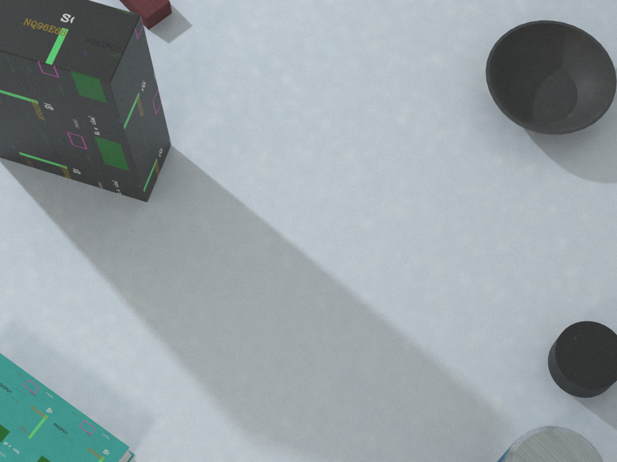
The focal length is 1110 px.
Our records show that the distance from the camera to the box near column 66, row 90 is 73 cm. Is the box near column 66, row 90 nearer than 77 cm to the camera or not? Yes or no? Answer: Yes.
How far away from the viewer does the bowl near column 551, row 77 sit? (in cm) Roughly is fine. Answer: Roughly 91 cm.
